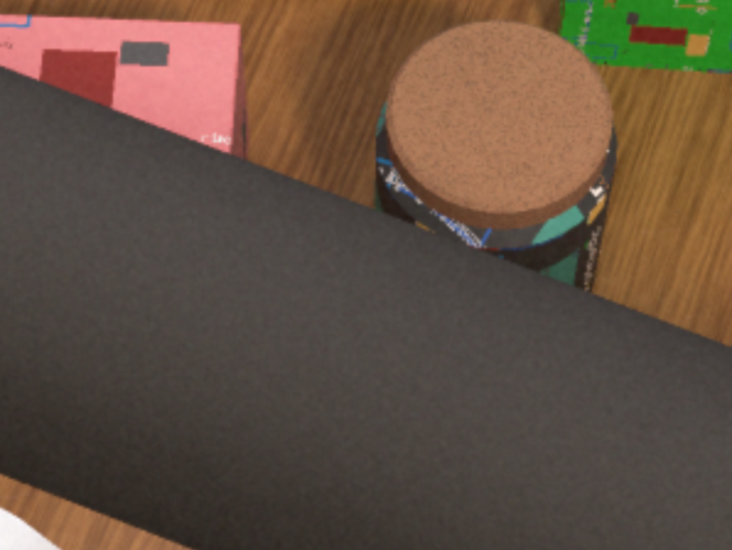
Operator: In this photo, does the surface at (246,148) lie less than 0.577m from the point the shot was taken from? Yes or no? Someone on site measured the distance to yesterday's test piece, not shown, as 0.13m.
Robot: no
